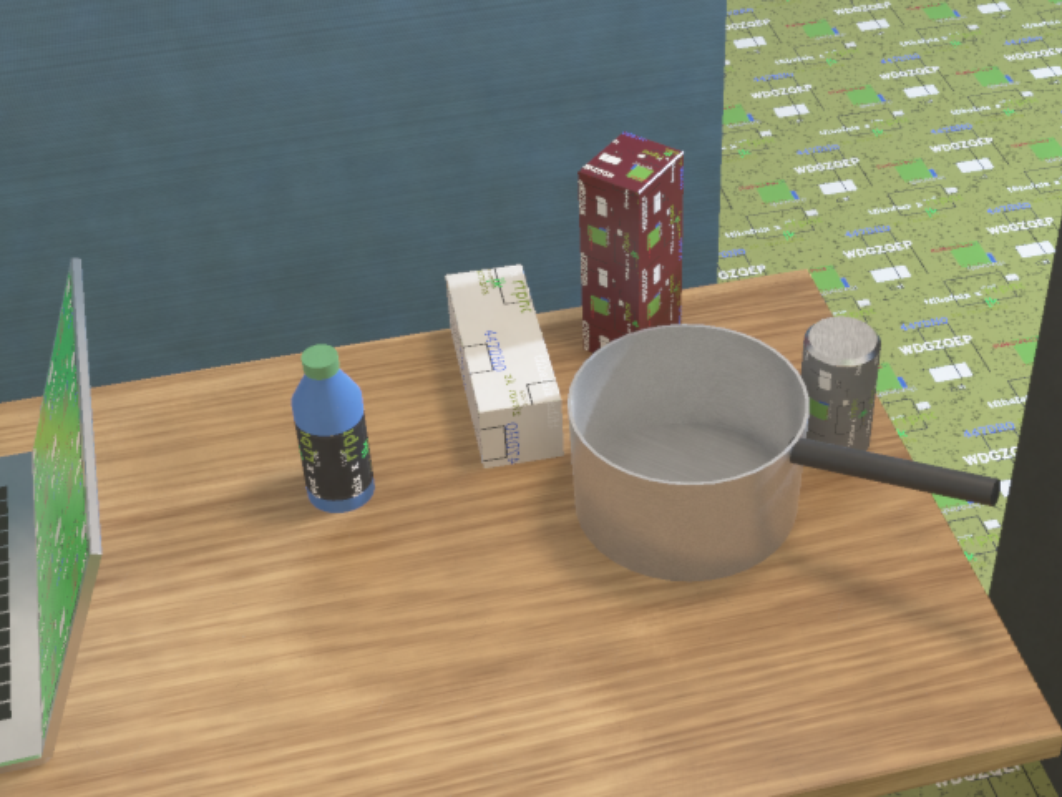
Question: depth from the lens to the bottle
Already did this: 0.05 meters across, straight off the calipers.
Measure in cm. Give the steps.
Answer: Physical span: about 5.0 cm (your figure)
Edges: (298, 434), (363, 423)
Apparent span = sqrt((363 - 298)^2 + (434 - 423)^2) = 66 px
Focal length: about 1740 px
Distance = focal length * physical span / apparent span = 1740 * 5.0 / 66 = 131.8 cm
